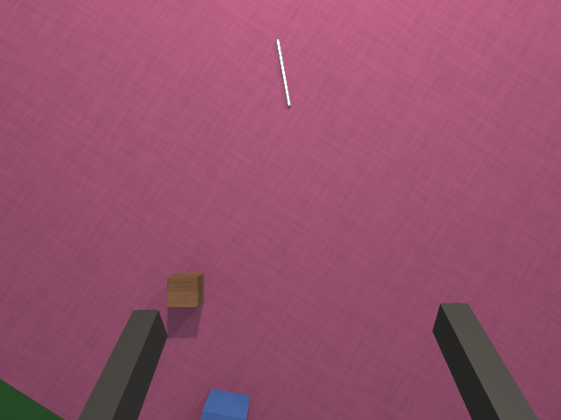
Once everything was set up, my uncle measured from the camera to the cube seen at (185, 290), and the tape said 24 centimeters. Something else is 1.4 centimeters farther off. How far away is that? 25.4 centimeters
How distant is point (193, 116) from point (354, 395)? About 25.6 centimeters
